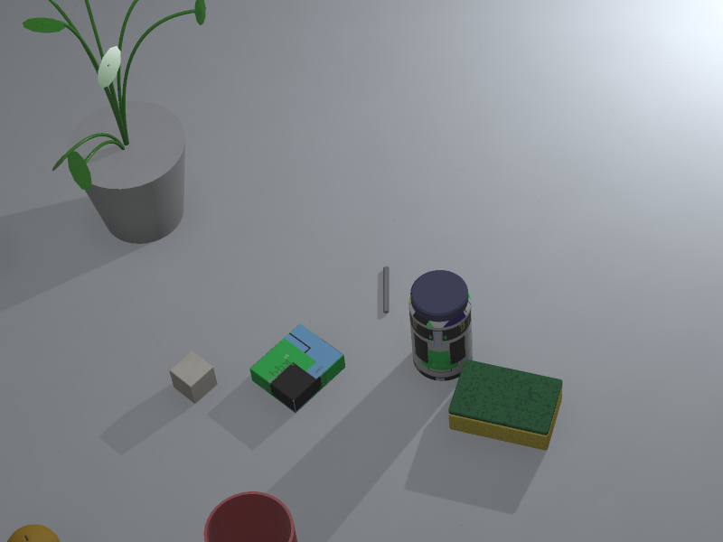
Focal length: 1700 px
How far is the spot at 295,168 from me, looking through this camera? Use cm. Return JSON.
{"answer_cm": 216}

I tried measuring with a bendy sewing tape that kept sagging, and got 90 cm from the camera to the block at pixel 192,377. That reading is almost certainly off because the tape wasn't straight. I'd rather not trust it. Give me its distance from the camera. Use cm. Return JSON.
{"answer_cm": 192}

